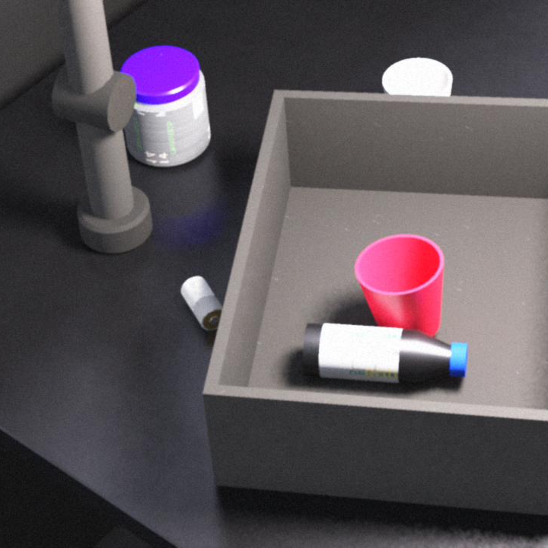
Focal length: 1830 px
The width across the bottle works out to 0.05 metres.
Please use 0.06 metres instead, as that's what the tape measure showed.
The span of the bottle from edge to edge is 0.06 metres.
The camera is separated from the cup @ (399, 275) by 2.14 metres.
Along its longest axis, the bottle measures 0.18 metres.
